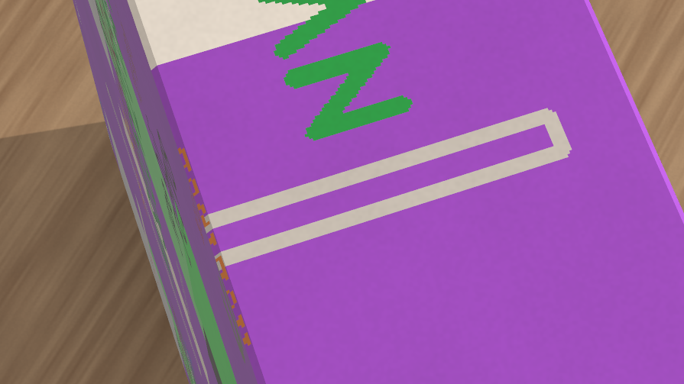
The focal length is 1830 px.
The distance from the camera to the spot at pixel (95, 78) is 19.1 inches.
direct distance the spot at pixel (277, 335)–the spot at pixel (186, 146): 1 inch
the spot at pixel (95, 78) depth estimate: 19.1 inches
